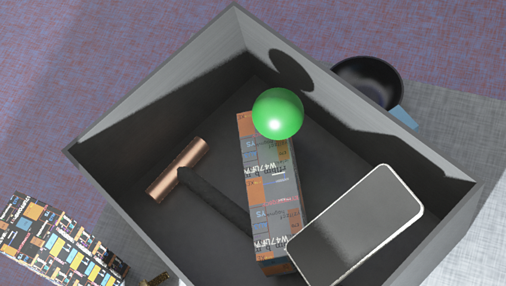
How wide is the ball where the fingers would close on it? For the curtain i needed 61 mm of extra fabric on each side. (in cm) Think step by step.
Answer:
Depth ≈ 78.3 cm
Endpoints: (259, 131), (296, 95)
Span in pixels = √((296 - 259)² + (131 - 95)²) = 52 px
Focal length ≈ 630 px
Physical span = depth · span in pixels / focal length = 78.3 · 52 / 630 = 6.5 cm
